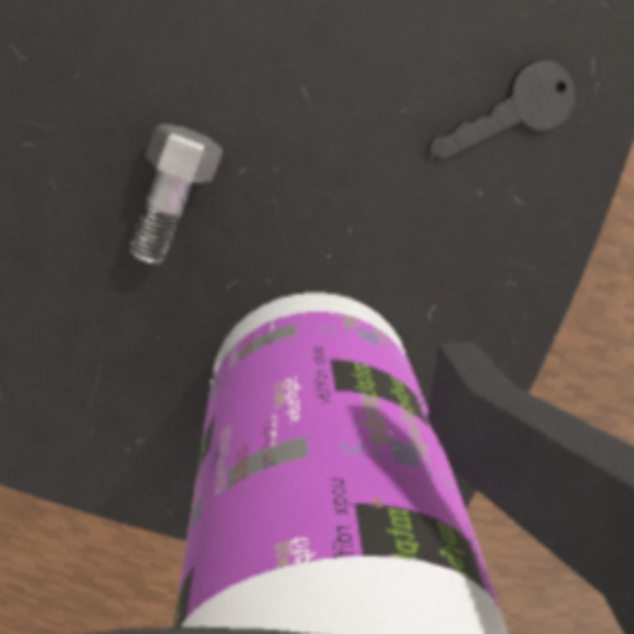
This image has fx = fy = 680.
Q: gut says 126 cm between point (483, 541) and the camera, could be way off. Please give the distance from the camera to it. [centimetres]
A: 130 cm
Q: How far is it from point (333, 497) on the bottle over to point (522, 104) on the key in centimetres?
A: 14 cm
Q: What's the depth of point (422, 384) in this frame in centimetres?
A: 25 cm
